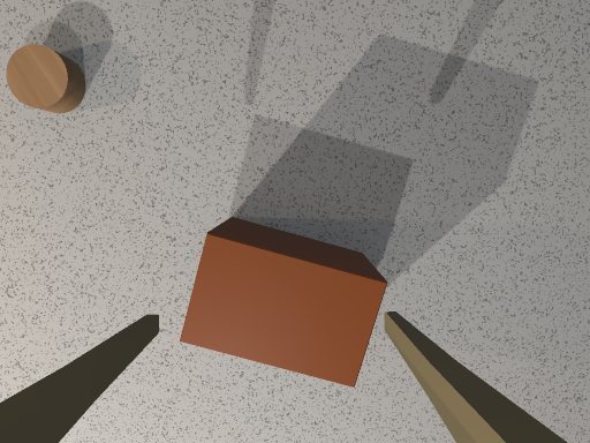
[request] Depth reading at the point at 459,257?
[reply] about 29.8 cm
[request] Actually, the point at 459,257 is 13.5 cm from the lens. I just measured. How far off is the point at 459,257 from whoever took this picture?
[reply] 13.5 cm
